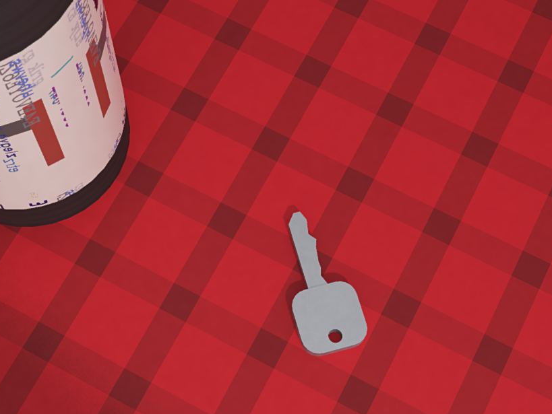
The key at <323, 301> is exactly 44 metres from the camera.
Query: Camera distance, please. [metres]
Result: 44 metres can't be right. It looks like about 0.284 metres.
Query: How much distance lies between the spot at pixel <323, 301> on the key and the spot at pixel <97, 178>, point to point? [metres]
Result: 0.074 metres.
